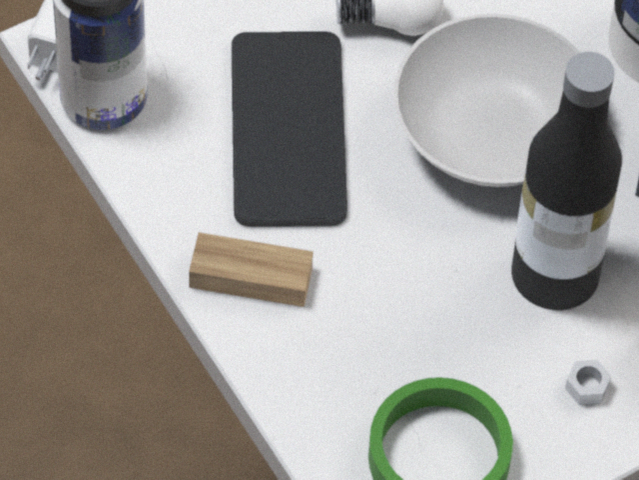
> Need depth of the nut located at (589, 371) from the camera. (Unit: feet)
About 6.7 ft
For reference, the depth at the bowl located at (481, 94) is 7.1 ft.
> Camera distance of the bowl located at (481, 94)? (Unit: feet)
7.1 ft
